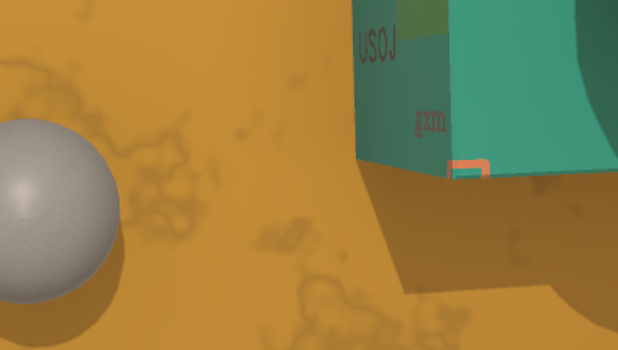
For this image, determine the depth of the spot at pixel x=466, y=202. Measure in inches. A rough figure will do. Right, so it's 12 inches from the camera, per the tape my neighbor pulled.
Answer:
12 inches
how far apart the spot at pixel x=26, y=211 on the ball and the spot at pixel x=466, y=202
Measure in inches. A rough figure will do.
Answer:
6 inches
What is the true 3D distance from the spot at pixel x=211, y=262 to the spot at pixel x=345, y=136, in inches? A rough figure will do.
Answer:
2 inches
